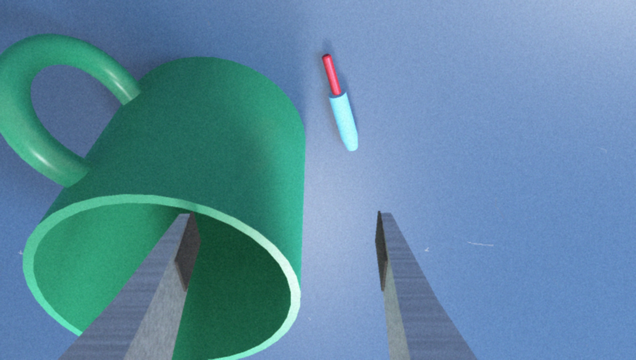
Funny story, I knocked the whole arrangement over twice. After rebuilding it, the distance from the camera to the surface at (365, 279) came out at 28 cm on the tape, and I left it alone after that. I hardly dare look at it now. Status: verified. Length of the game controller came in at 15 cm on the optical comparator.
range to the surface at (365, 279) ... 28 cm.
